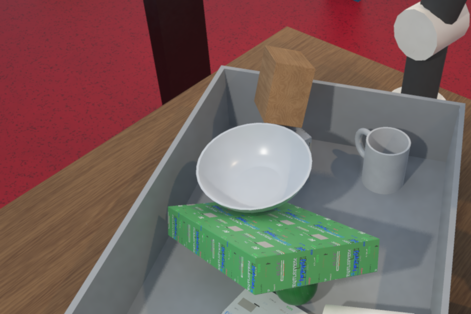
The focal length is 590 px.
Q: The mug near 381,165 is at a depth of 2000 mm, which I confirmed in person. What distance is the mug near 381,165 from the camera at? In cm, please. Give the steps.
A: Depth ≈ 200.0 cm (from the question)
There's nothing to calculate: the depth is 200.0 cm.
